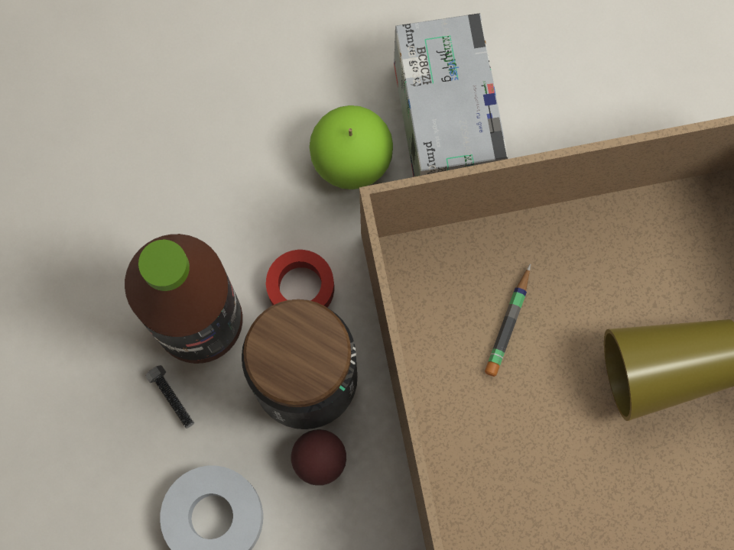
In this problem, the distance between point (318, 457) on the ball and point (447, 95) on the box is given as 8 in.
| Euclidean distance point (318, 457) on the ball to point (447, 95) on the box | 8 in |
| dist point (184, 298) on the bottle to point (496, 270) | 7.7 in |
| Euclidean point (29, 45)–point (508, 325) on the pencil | 12.7 in |
